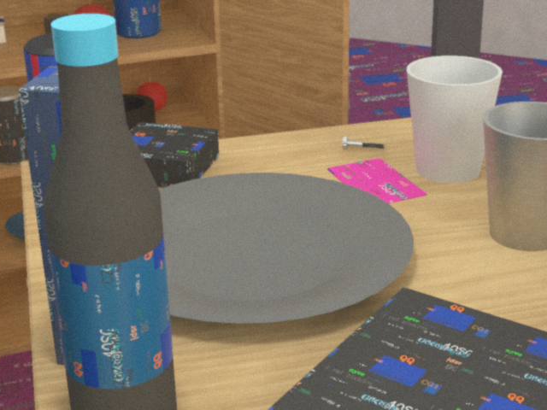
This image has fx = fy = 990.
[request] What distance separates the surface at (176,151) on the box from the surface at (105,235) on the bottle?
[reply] Approx. 36.9 centimetres
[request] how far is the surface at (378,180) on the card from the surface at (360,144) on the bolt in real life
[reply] Approx. 6.9 centimetres
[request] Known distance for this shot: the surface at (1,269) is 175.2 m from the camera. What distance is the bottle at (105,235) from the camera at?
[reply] Approx. 48.9 centimetres
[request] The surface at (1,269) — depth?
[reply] 175.2 m can't be right. It looks like about 175.2 centimetres.
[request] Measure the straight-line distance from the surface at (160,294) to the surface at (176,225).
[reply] Approx. 25.2 centimetres
